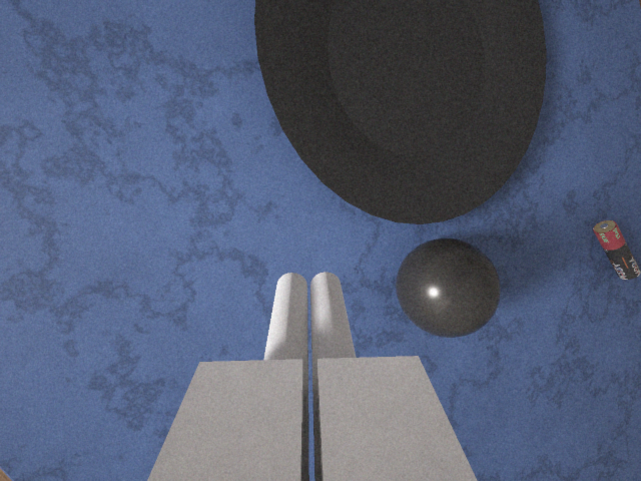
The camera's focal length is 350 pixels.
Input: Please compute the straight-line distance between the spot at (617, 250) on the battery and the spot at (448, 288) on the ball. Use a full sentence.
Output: Measured in 3D, the distance from the spot at (617, 250) on the battery to the spot at (448, 288) on the ball is 24.1 cm.
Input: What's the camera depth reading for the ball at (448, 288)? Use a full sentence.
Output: Measured from the camera, the ball at (448, 288) is 20.8 cm away.
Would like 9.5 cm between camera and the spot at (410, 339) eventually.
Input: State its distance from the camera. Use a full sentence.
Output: Measured from the camera, the spot at (410, 339) is 27.4 cm away.
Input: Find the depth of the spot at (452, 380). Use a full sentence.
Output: The distance from the camera to the spot at (452, 380) is 29.4 cm.
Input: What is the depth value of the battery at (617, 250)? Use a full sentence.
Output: Seen from the camera, the battery at (617, 250) lies at a depth of 33.3 cm.
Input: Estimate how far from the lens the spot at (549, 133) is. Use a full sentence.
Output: The depth at the spot at (549, 133) is 30.8 cm.
